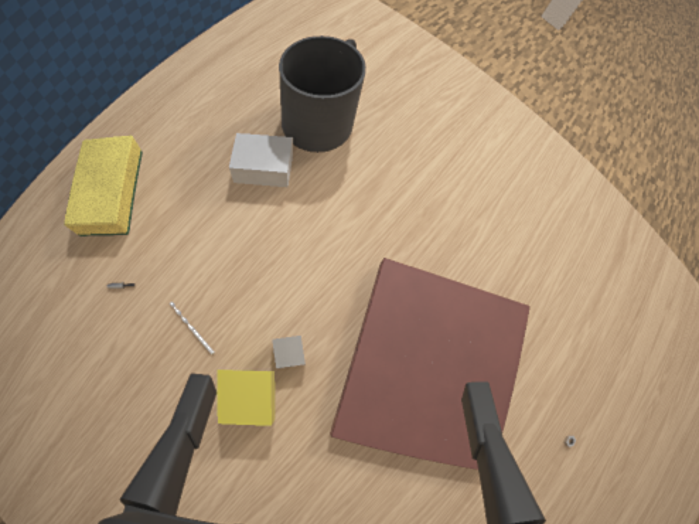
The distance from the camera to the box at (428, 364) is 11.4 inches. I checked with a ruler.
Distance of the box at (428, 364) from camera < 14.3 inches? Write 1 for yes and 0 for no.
1
